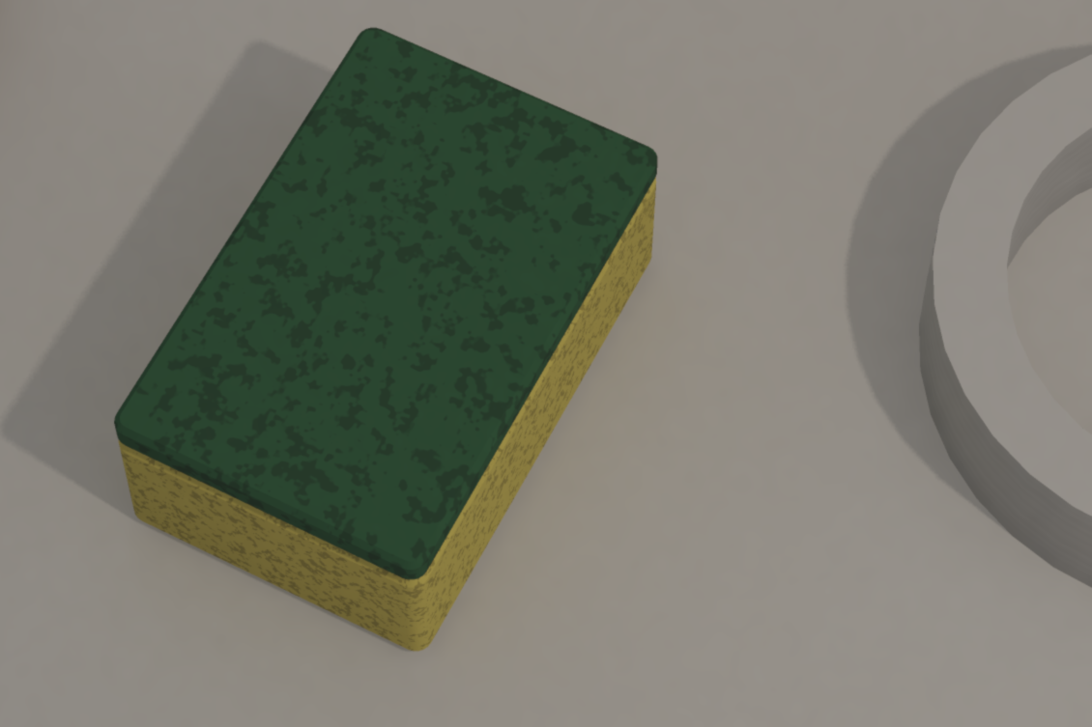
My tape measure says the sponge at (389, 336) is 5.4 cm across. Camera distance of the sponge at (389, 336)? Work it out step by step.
Physical size: about 5.4 cm, as given
Edges: (229, 238), (555, 425)
Size in pixels = sqrt((555 - 229)^2 + (425 - 238)^2) = 376 px
Focal length: about 3570 px
Distance from the camera = focal length * physical size / size in pixels = 3570 * 5.4 / 376 = 51.3 cm
